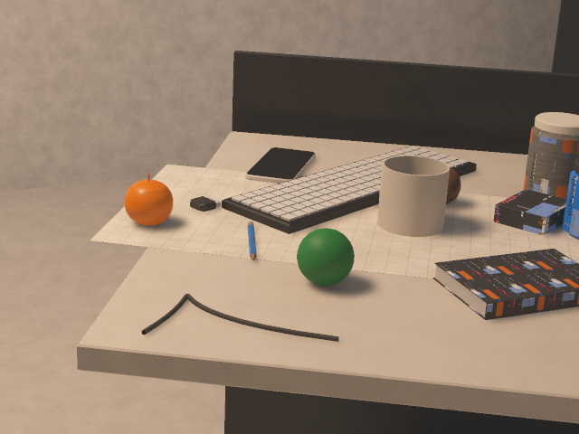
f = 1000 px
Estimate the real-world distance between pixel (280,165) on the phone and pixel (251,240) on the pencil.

It comes to 0.322 m.

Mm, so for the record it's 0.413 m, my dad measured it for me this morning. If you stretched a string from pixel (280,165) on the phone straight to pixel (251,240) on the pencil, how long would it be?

It comes to 0.413 m.

